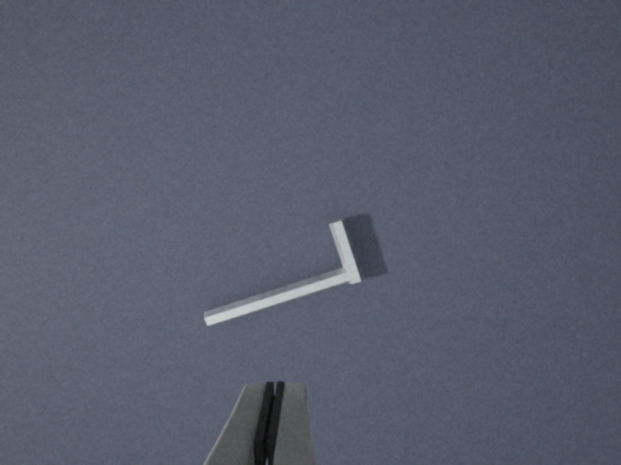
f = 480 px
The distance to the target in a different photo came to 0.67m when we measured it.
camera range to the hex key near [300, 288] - 0.202m
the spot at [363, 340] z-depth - 0.211m
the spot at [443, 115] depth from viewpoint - 0.196m
